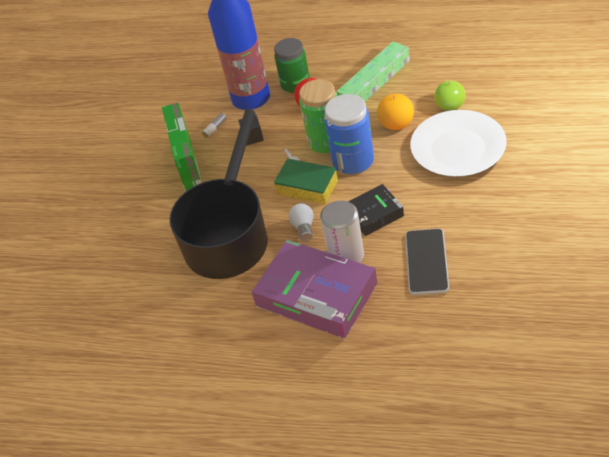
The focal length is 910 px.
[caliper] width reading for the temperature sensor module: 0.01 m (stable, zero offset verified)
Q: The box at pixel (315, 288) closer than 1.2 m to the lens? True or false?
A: False.
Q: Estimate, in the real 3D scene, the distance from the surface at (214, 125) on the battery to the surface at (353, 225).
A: Approximately 0.51 m.
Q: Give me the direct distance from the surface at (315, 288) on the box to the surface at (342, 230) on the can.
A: It's about 0.11 m.
